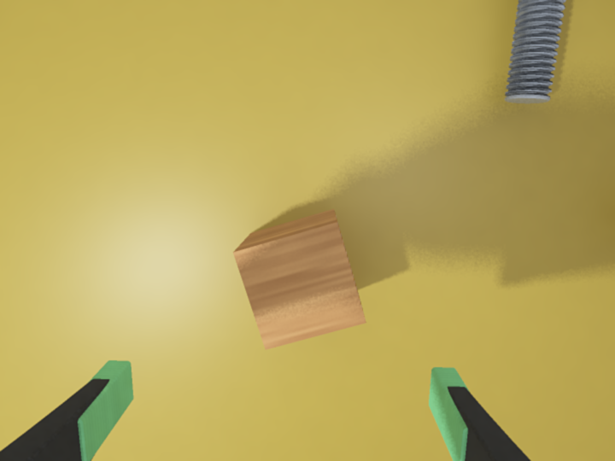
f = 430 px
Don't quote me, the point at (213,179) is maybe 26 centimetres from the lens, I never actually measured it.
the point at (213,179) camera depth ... 22.7 centimetres.
